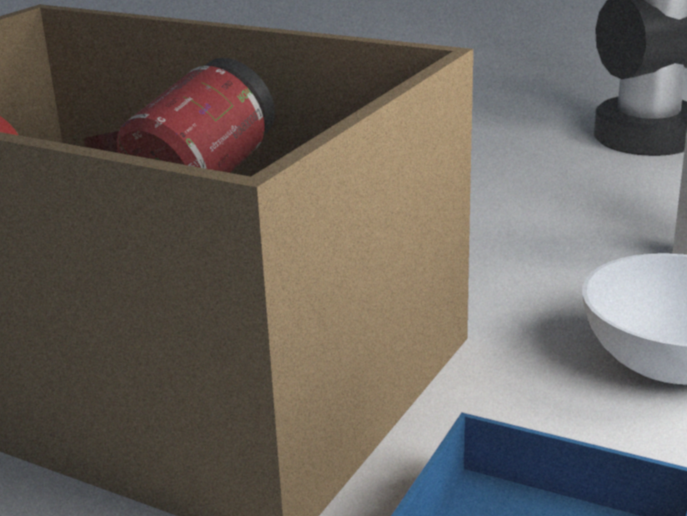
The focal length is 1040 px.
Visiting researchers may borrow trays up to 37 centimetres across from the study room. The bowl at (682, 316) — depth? 77.4 centimetres
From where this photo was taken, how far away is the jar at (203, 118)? 66.4 centimetres
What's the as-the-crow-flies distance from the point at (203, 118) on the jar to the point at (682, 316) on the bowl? 38.2 centimetres
